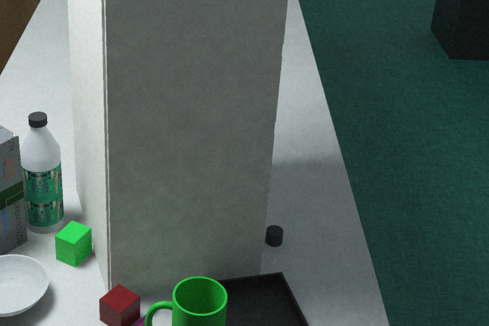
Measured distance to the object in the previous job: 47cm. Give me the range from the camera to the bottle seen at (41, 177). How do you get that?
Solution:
Physical span ~ 6.4 cm
Edges: (21, 174), (61, 171)
Span in the image = sqrt((61 - 21)**2 + (174 - 171)**2) = 40 px
Focal length ~ 760 px
Distance from the camera = focal length * physical span / span in the image = 760 * 6.4 / 40 = 121.6 cm
